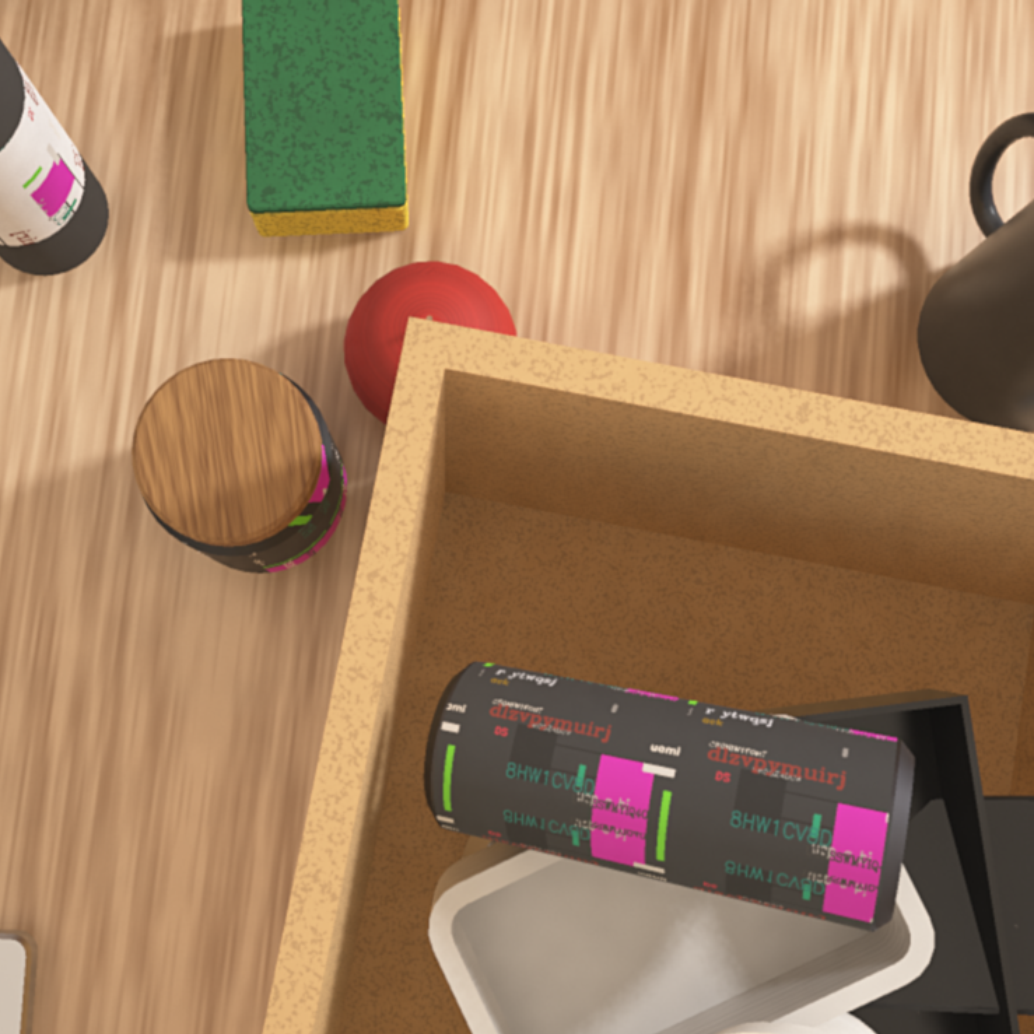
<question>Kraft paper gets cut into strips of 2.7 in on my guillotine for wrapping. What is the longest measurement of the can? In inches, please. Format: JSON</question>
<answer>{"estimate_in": 5.2}</answer>
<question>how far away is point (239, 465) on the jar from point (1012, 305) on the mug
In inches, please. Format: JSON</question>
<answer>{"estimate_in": 12.2}</answer>
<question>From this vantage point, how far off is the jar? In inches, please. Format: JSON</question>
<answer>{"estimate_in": 17.9}</answer>
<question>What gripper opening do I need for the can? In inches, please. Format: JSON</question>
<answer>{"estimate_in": 2}</answer>
